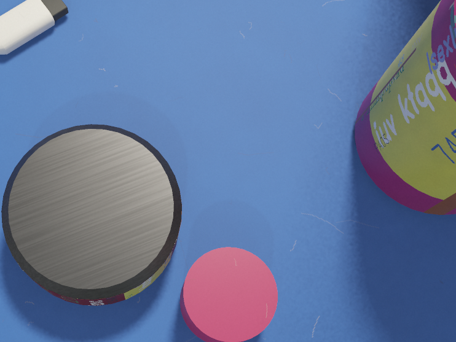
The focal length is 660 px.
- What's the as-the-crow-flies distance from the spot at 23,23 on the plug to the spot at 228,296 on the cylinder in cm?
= 18.5
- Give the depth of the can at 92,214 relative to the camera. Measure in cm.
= 30.4
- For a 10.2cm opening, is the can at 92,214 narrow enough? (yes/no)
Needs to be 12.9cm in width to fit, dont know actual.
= yes
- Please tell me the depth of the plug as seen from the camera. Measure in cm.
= 36.1
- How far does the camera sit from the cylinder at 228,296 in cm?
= 29.5
